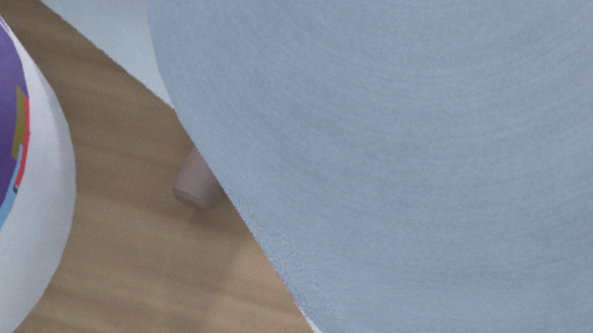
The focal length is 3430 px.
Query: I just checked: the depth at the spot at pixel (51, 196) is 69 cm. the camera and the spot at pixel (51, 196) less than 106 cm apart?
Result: Yes
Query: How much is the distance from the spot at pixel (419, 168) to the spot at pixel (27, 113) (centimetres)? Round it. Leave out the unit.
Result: 25
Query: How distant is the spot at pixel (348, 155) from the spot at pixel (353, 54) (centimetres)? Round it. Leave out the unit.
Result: 2
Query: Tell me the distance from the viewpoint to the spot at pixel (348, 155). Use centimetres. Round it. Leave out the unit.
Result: 43
